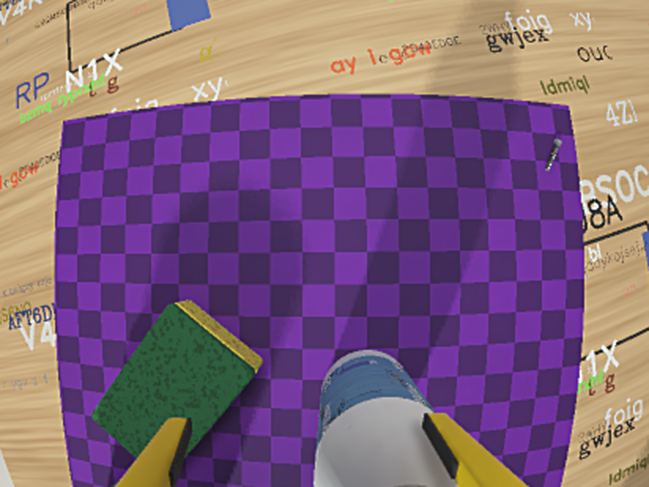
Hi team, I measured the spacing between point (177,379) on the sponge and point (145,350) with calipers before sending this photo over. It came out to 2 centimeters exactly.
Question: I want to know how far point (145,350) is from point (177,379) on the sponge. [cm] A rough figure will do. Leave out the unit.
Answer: 2

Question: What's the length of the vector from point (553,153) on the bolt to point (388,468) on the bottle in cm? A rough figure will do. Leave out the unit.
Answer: 19

